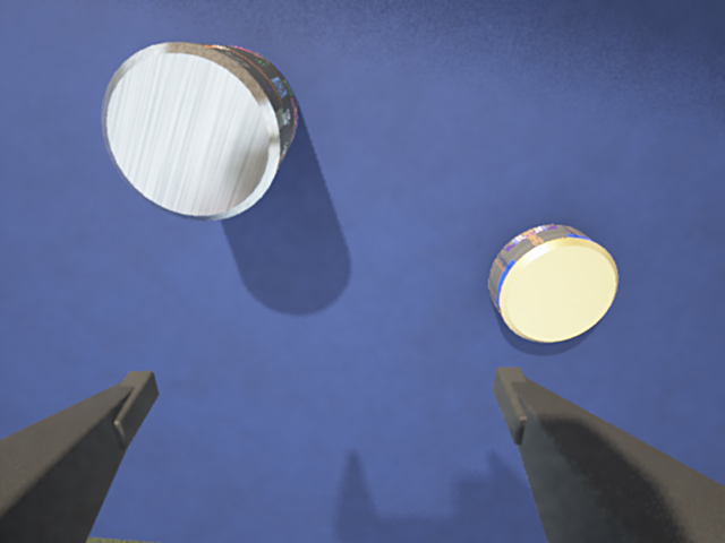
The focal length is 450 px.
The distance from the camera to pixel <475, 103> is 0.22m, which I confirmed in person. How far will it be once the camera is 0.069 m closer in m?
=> 0.151 m
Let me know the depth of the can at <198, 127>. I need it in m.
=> 0.14 m
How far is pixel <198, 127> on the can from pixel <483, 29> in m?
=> 0.142 m
